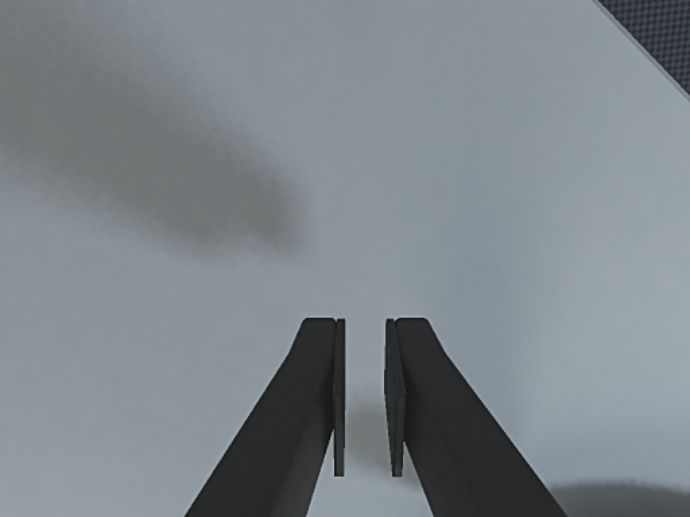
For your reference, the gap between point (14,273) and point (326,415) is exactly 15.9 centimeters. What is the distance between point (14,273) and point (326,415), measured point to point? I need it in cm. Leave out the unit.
15.9
